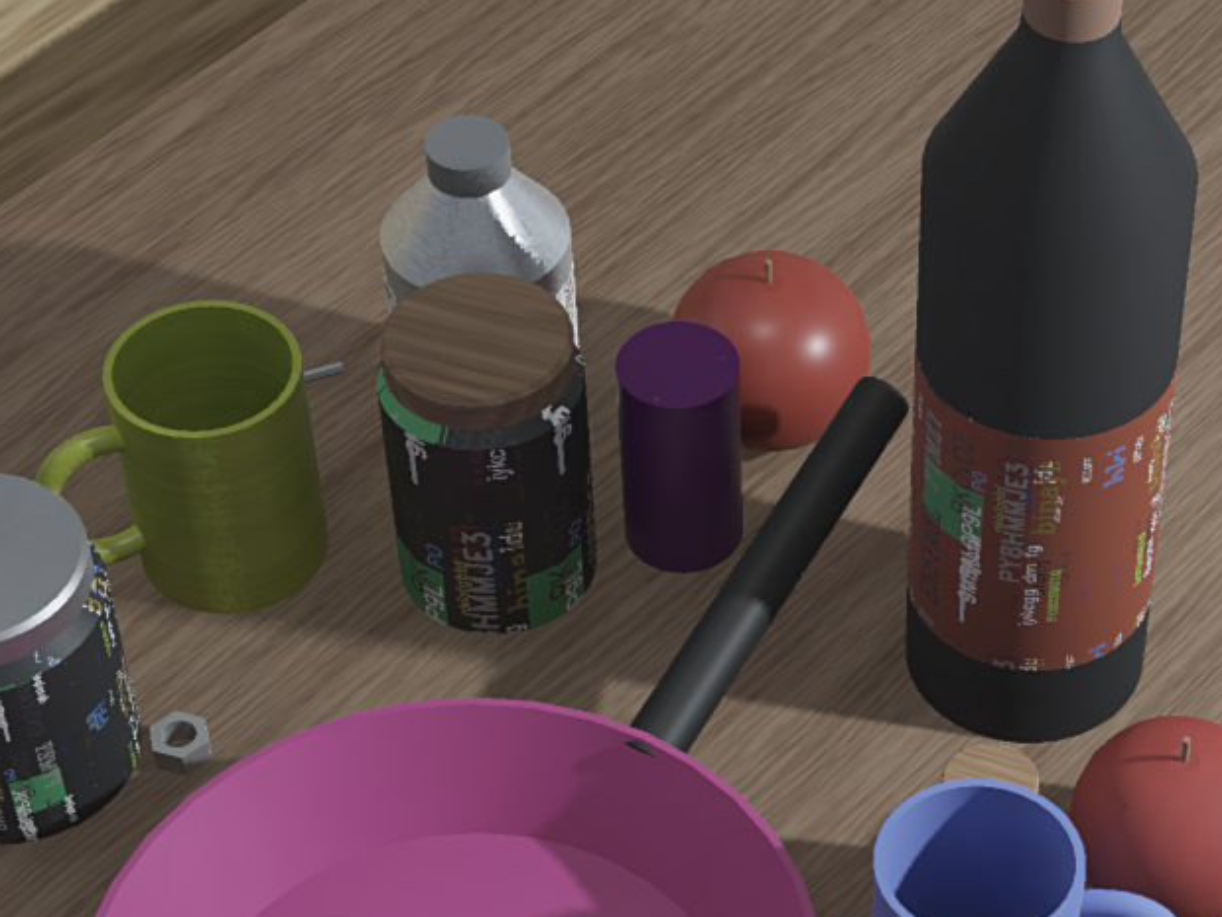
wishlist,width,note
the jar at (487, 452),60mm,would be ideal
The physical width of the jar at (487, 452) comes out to 70mm.
